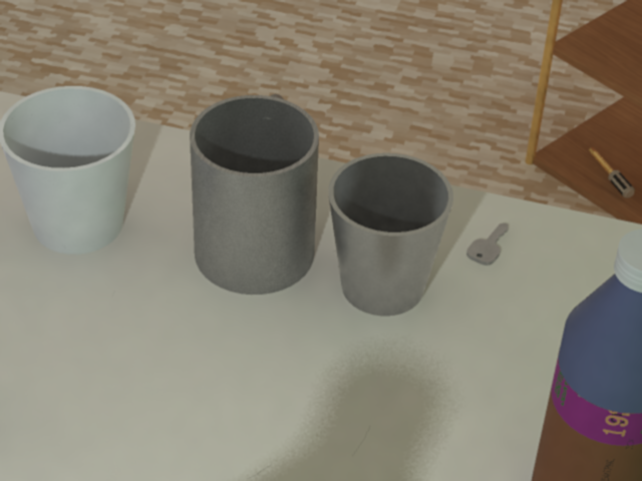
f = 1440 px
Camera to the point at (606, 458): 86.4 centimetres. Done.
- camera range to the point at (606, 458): 86.4 centimetres
